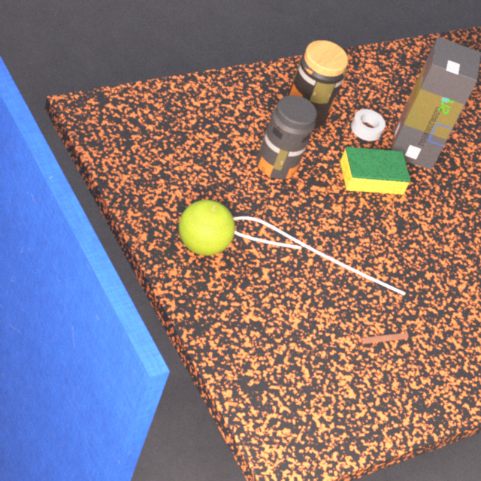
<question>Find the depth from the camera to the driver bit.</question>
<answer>1.85 m</answer>
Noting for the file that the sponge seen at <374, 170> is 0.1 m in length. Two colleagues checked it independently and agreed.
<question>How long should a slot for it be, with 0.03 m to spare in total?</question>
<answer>0.13 m</answer>
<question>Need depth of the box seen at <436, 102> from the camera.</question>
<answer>1.96 m</answer>
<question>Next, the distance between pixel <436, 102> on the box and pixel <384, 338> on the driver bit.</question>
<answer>0.38 m</answer>
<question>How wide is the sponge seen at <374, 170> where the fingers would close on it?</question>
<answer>0.07 m</answer>
